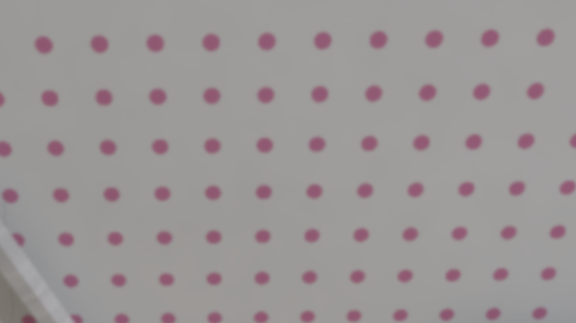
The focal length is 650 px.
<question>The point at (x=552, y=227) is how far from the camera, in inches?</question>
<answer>Roughly 6.2 inches</answer>
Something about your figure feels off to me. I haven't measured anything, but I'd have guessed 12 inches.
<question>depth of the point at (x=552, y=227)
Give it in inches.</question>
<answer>Roughly 6.2 inches</answer>
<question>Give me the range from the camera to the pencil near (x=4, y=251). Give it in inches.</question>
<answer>Roughly 5.3 inches</answer>
